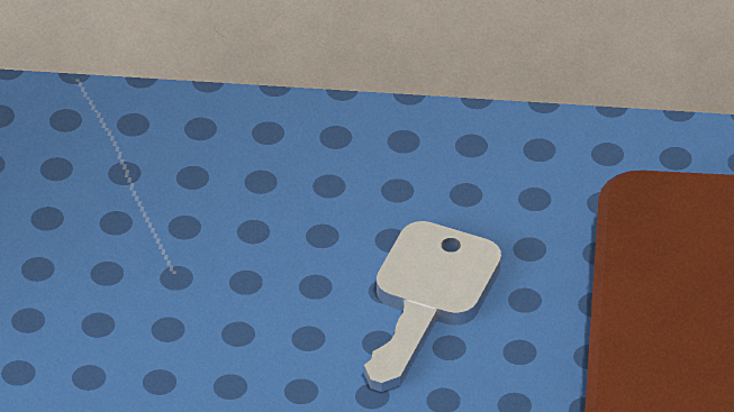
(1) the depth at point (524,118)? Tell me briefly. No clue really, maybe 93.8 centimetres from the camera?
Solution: The depth is 103.8 centimetres.
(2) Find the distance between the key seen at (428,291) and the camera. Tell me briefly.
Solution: Somewhere near 99.9 centimetres.
